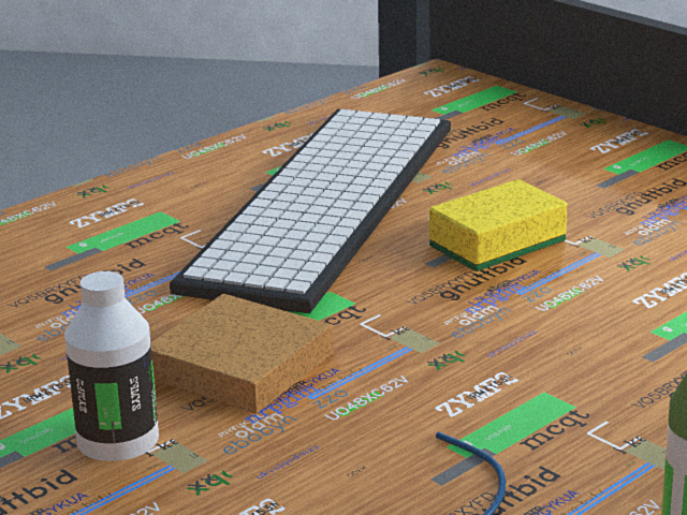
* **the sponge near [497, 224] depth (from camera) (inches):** 56
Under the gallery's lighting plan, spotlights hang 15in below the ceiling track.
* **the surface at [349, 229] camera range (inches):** 58.1
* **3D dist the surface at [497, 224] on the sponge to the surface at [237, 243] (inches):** 9.2
